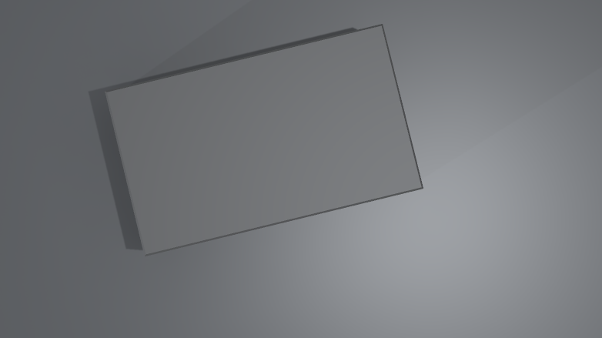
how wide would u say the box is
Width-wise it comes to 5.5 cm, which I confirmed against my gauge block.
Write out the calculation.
True span ≈ 5.5 cm (your figure)
So the width is 5.5 cm.
